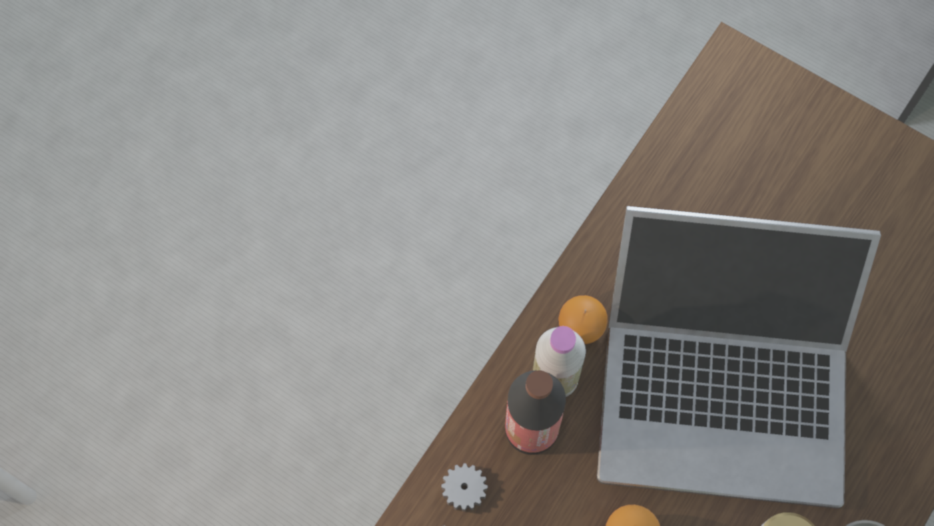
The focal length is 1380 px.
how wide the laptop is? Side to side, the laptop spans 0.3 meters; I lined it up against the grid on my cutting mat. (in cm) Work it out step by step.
Physical span ≈ 30.0 cm (as stated)
So the width is 30.0 cm.
